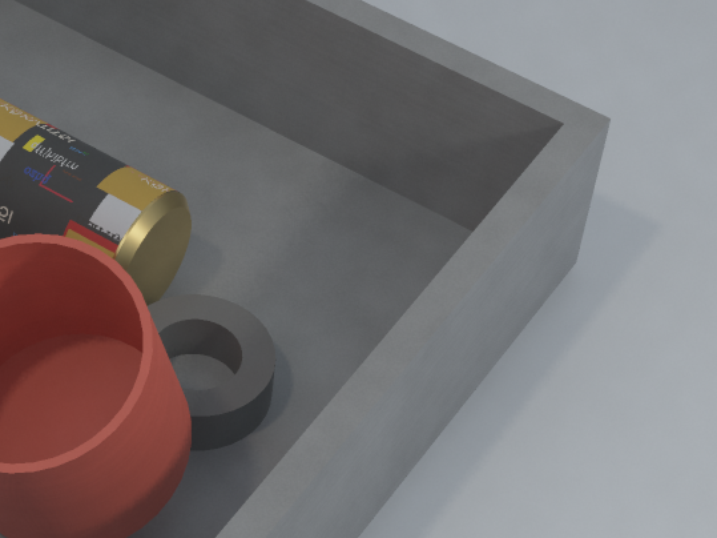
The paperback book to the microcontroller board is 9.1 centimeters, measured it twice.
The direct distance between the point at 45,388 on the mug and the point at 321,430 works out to 11.1 centimeters.
